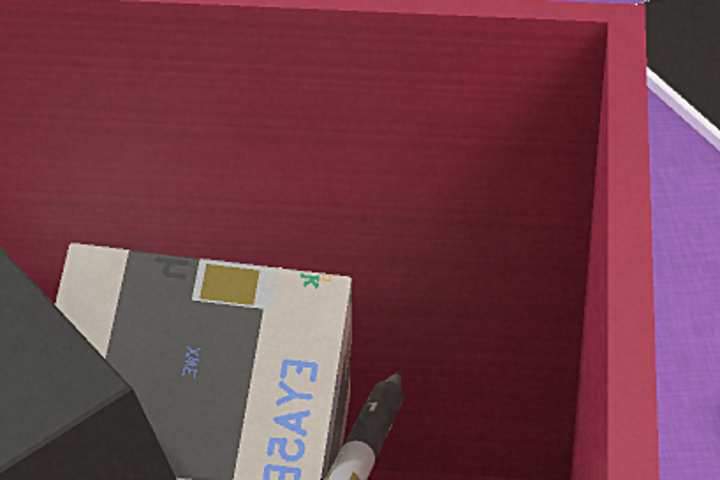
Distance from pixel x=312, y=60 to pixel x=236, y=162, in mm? 41 mm
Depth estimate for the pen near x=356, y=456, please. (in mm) 403 mm
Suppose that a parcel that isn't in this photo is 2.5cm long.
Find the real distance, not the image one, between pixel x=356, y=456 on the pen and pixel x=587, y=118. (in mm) 123 mm
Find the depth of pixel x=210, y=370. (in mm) 405 mm
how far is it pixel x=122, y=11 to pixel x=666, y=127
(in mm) 311 mm
